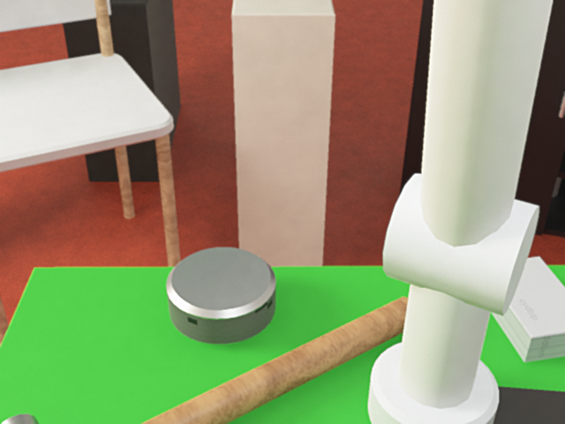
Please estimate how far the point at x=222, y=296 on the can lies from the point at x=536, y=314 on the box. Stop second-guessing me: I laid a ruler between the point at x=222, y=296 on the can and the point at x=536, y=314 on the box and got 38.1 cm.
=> 38.1 cm
